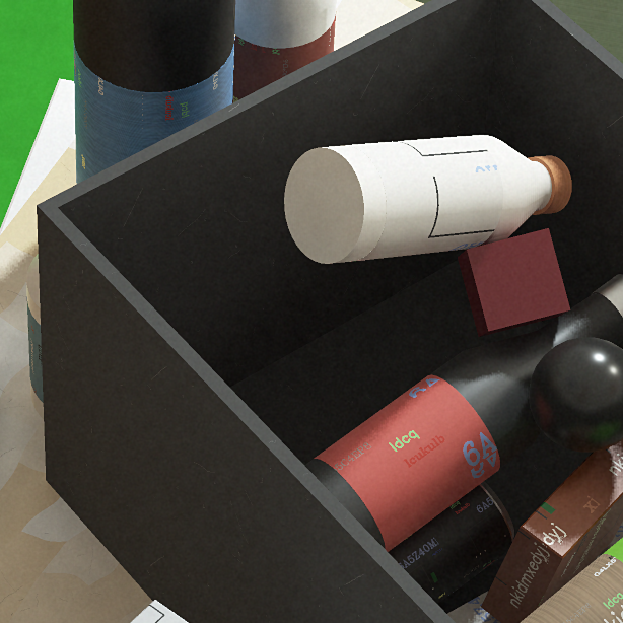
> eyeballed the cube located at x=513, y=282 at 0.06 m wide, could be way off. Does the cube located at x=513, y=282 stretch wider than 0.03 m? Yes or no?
Yes
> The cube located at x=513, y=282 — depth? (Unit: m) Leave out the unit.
1.59
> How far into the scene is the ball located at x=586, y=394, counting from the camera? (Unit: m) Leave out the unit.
1.55
